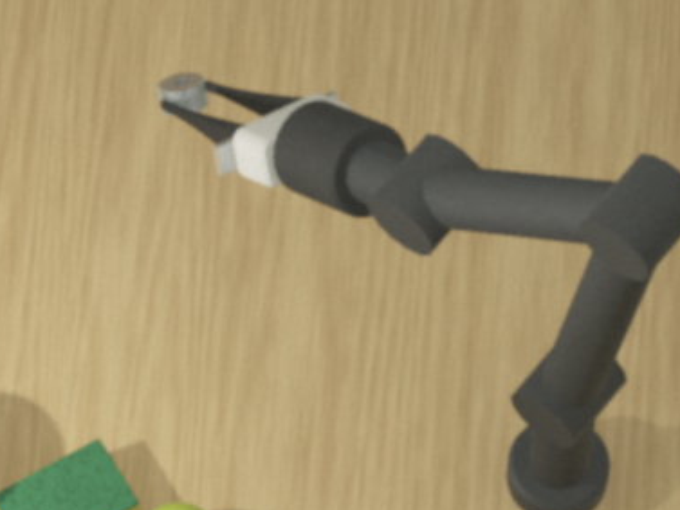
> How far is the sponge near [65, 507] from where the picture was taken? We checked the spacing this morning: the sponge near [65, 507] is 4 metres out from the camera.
4 metres
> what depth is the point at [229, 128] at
3.87 metres
